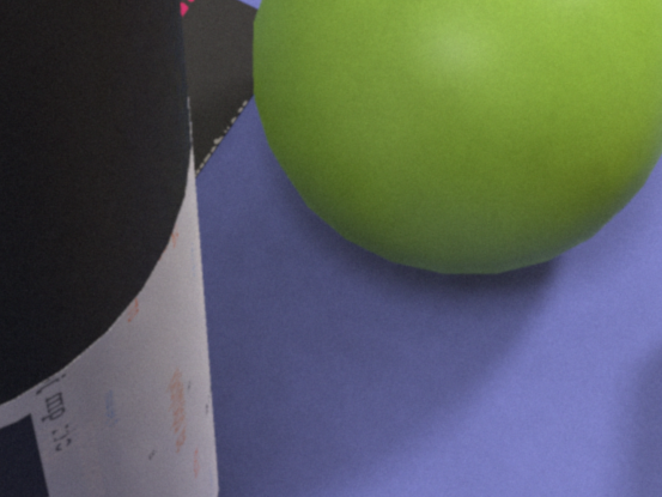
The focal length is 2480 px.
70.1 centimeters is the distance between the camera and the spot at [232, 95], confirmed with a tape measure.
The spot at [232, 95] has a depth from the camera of 70.1 centimeters.
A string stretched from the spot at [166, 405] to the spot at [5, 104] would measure 14.2 centimeters.
